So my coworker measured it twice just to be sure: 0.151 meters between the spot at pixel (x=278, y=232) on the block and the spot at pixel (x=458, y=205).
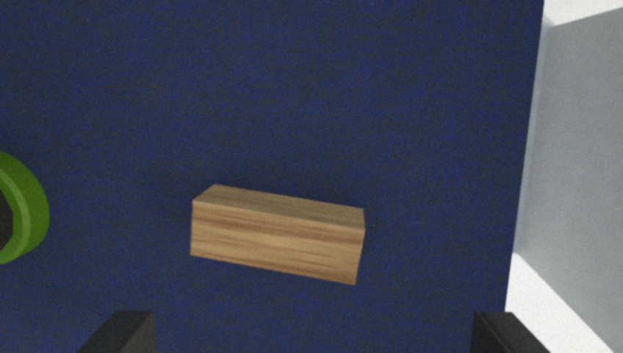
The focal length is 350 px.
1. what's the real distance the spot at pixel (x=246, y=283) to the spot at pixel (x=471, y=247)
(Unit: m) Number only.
0.205
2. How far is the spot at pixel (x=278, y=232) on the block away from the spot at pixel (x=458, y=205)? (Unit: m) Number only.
0.151
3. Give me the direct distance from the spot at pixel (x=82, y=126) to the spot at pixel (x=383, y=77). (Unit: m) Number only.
0.262
